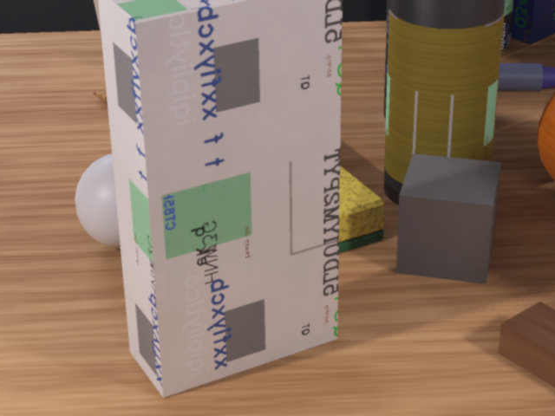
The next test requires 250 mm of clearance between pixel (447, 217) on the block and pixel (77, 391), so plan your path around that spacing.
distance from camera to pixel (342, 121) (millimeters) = 781
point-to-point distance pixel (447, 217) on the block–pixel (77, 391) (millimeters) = 197
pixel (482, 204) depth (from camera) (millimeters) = 599
